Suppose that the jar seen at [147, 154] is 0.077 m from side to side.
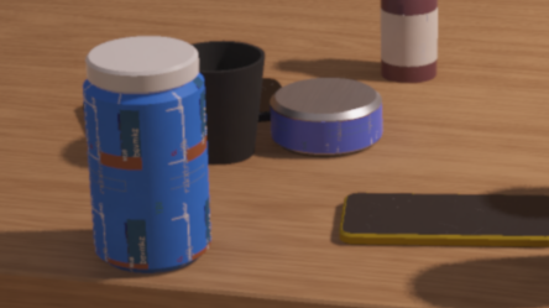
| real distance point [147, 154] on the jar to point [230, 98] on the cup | 0.188 m |
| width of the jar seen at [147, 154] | 0.077 m |
